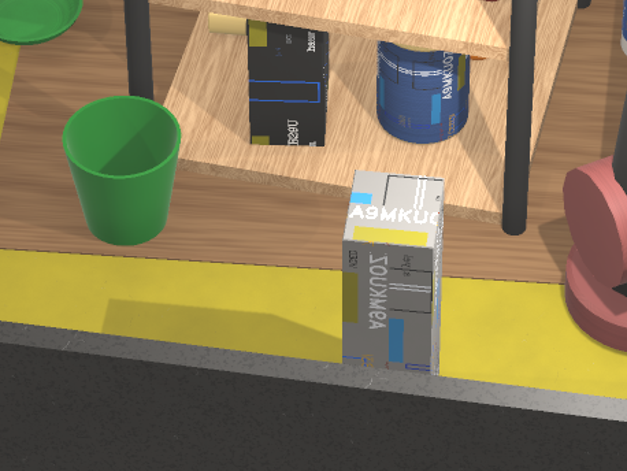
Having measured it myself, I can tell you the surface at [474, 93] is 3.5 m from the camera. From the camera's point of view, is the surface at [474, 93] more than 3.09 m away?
yes
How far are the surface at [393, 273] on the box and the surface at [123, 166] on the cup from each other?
Straight line: 0.44 m.
